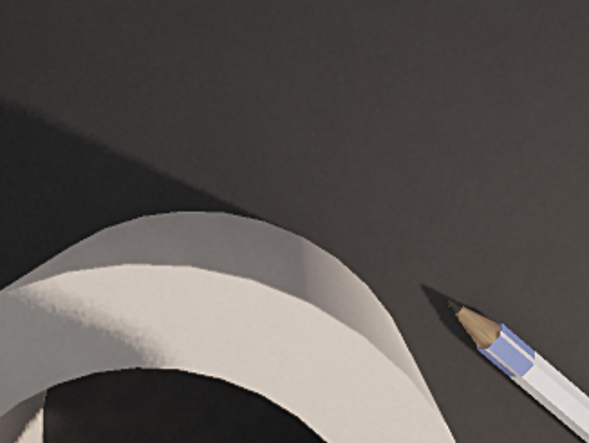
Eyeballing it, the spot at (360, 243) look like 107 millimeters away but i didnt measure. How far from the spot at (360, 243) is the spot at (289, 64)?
about 44 millimeters

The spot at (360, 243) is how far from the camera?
about 139 millimeters

